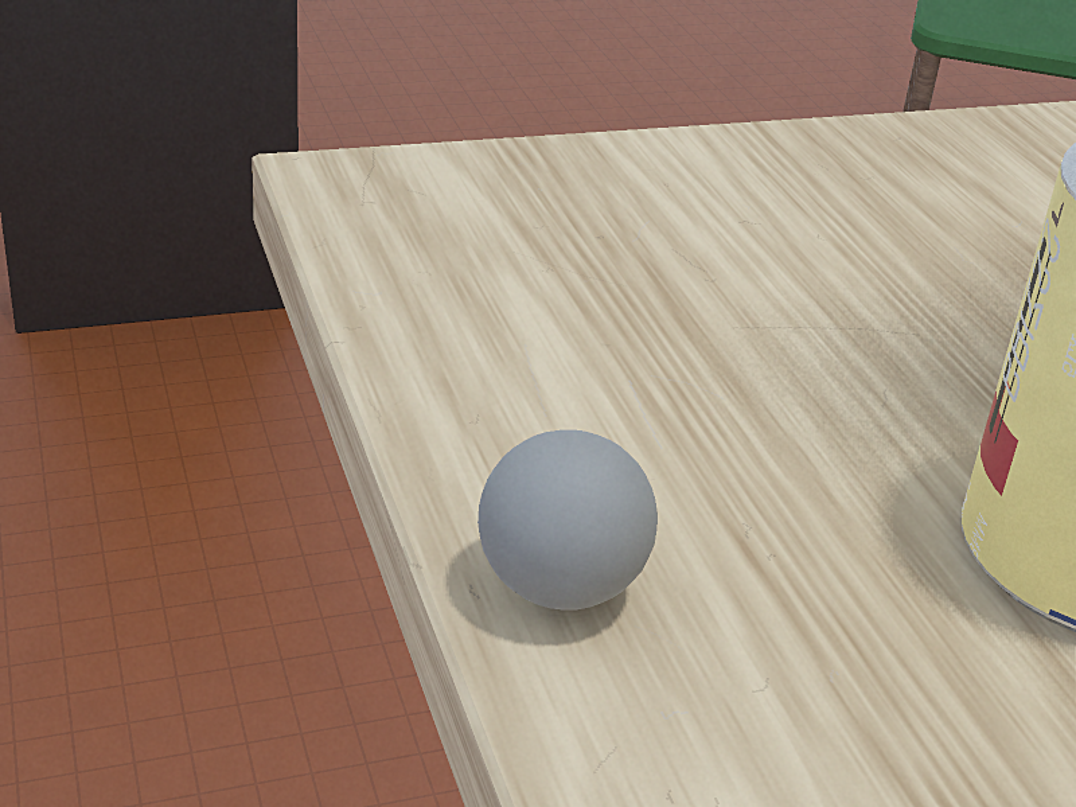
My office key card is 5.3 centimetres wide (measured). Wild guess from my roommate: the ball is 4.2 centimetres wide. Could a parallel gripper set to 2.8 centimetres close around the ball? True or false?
false

